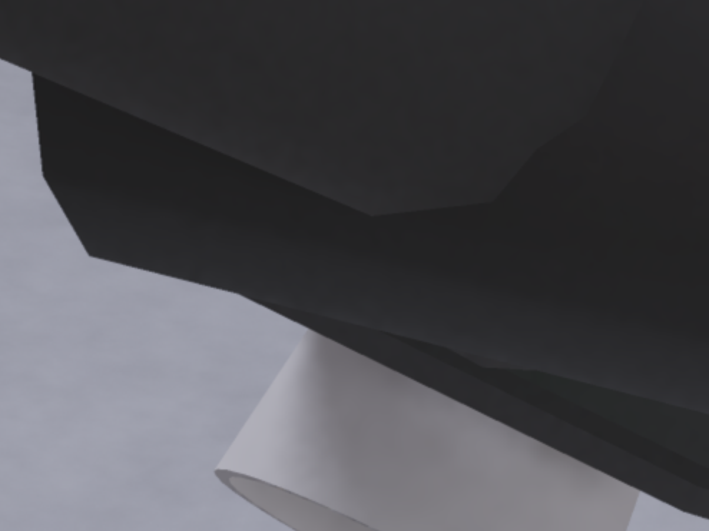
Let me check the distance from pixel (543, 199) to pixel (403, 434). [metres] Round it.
Straight line: 0.23 m.
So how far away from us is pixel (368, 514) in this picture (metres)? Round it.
I'd estimate 0.61 m.
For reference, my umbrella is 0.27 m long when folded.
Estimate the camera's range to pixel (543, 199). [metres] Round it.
Roughly 0.39 m from the viewpoint.
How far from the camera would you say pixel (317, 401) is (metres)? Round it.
Pixel (317, 401) sits about 0.62 m away.
